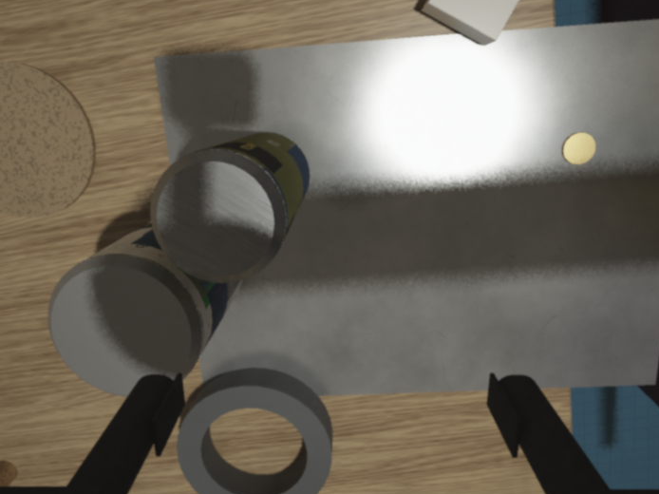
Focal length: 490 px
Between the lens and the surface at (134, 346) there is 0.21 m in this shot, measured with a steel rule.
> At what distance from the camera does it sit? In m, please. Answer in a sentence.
The surface at (134, 346) has a depth from the camera of 0.21 m.
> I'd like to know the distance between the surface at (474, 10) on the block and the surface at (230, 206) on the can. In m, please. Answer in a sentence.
Taking depth into account, the surface at (474, 10) on the block and the surface at (230, 206) on the can are 0.165 m apart.
